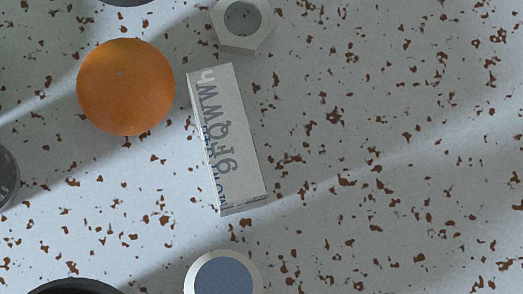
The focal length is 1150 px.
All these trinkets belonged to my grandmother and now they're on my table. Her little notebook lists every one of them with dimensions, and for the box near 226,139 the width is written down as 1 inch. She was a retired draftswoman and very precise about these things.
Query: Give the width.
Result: According to the information above, 1 inch.
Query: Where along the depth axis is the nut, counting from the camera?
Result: 25 inches from the camera.
